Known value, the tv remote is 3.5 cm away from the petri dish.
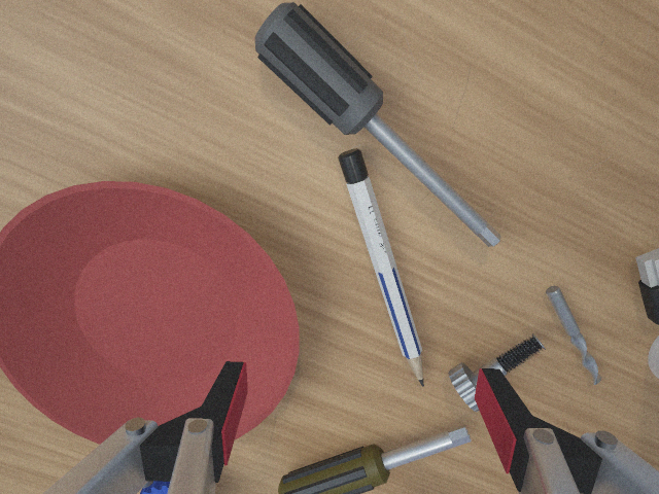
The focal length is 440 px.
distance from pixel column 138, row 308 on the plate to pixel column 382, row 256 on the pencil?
around 12.6 cm

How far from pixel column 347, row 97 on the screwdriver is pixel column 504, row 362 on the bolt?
around 15.2 cm

